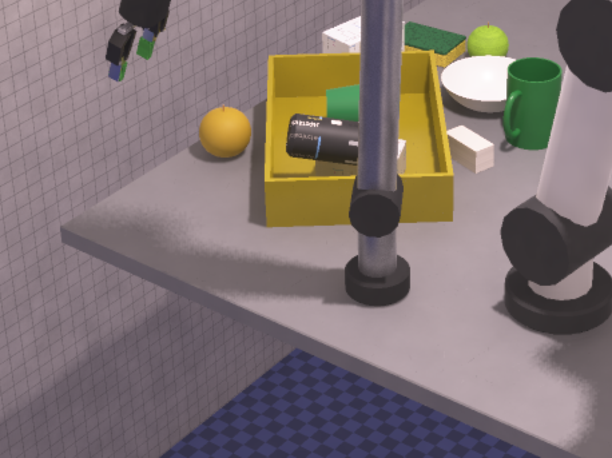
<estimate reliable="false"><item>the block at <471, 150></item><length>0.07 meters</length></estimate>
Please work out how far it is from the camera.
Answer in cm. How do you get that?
True size ≈ 7.7 cm
Edges: (448, 136), (492, 164)
Apparent size = √((492 - 448)² + (164 - 136)²) = 52 px
Focal length ≈ 1670 px
Distance from the camera = focal length · true size / apparent size = 1670 · 7.7 / 52 = 247.3 cm
